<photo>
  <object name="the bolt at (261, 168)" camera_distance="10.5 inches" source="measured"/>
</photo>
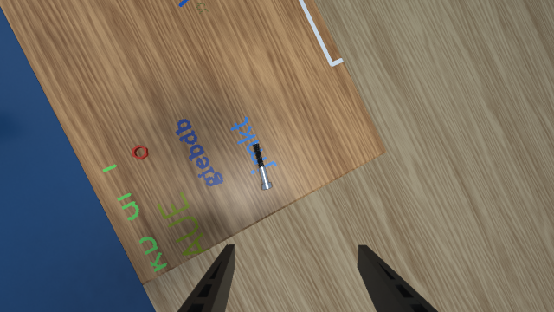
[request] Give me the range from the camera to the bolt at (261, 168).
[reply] 10.5 inches
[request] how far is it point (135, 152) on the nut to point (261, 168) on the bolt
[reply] around 4.7 inches
